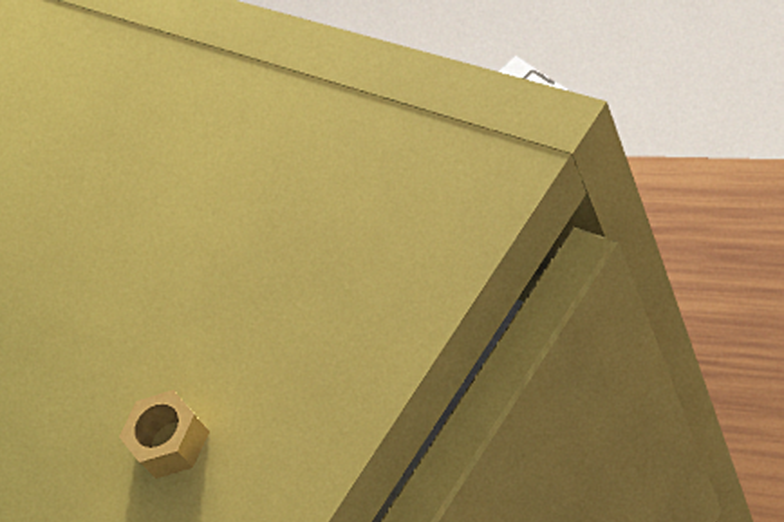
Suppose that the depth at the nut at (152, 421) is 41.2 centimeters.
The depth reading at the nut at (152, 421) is 41.2 centimeters.
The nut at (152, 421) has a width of 2.3 centimeters.
